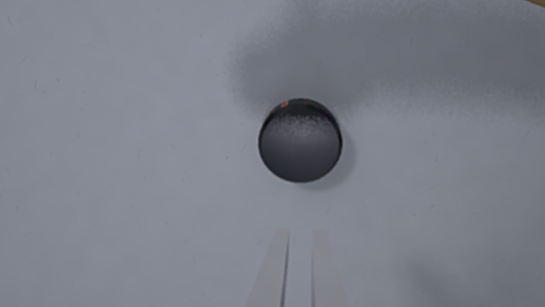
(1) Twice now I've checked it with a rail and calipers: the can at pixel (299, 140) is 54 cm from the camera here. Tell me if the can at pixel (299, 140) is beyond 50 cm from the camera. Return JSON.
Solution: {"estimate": true}
